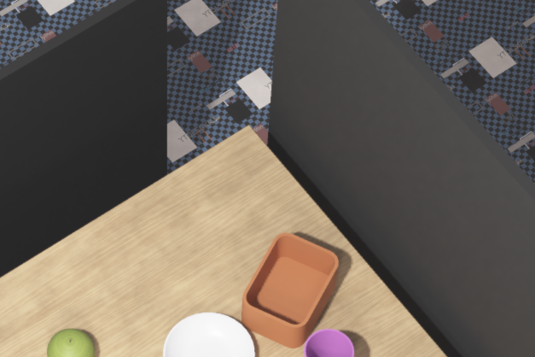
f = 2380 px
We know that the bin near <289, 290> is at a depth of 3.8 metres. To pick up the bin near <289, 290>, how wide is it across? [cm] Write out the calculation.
Distance from the camera ≈ 380.0 cm (from the question)
Endpoints: (255, 271), (323, 309)
Span in pixels = √((323 - 255)² + (309 - 271)²) = 78 px
Physical span = distance from the camera × span in pixels / focal length = 380.0 × 78 / 2380 = 12.5 cm
